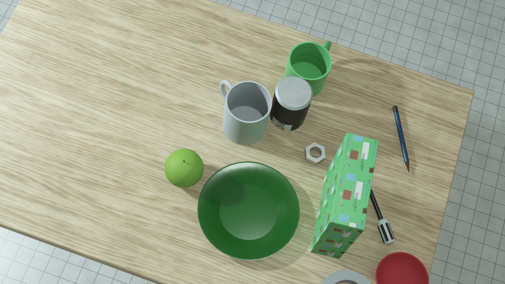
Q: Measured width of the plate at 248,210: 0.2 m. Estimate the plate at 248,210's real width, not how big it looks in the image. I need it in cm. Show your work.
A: Physical size ≈ 20.0 cm (given)
So the width is 20.0 cm.
